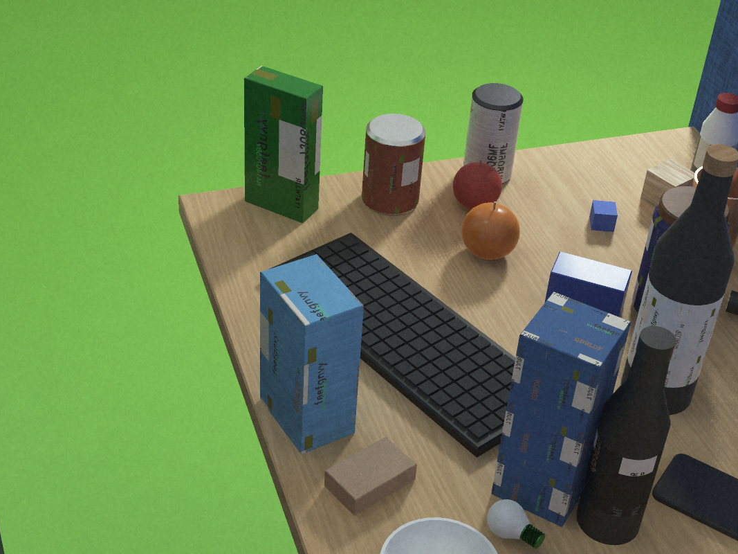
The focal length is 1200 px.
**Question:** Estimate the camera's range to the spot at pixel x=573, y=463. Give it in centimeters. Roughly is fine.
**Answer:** 109 cm or so.

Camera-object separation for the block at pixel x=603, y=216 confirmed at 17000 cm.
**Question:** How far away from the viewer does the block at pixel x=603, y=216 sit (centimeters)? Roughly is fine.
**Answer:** 17000 cm can't be right. It looks like about 151 cm.

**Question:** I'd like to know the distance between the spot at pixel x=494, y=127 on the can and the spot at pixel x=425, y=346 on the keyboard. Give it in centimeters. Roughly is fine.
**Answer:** About 36 cm, straight-line.

